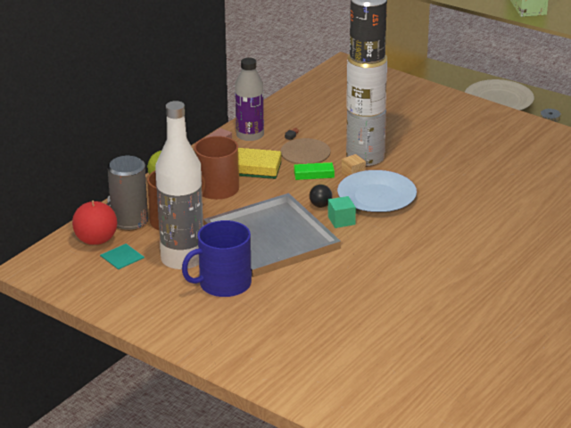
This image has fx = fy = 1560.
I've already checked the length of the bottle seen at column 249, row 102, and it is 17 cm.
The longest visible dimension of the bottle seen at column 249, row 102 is 17 cm.
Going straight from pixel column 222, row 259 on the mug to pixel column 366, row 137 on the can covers 50 cm.
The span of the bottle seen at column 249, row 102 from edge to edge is 5 cm.
